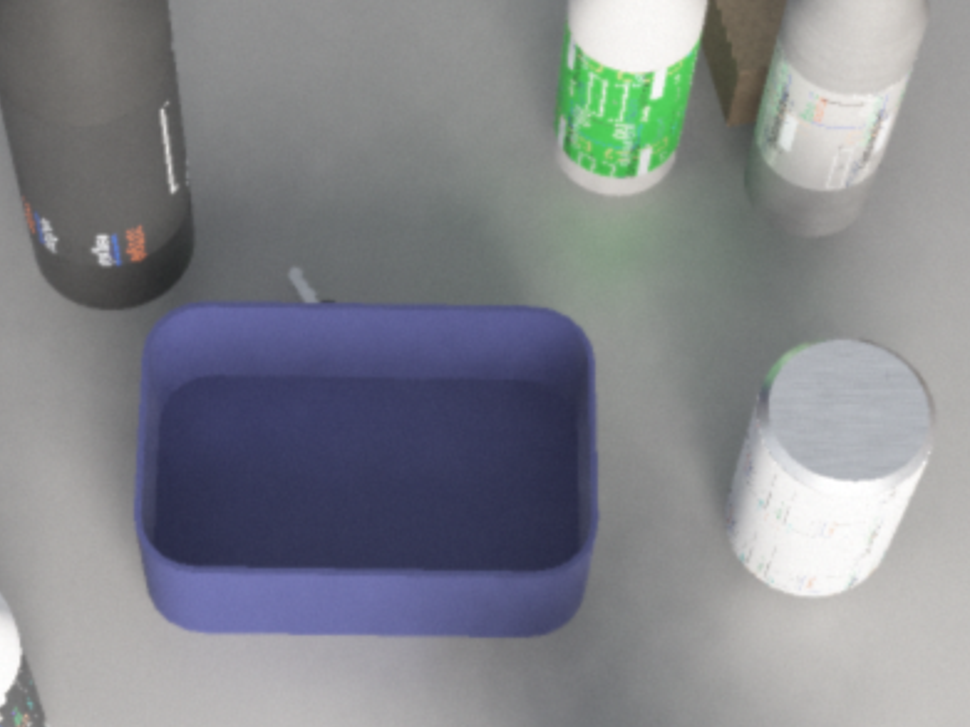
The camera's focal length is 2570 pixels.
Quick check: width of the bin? Around 20.3 centimeters across.
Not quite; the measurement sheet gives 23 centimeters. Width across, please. 23 centimeters
